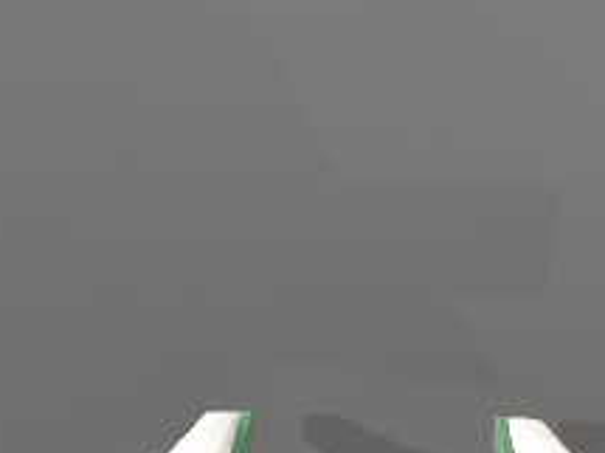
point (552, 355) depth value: 0.1 m
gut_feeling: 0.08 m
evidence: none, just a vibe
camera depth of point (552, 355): 0.1 m
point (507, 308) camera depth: 0.1 m
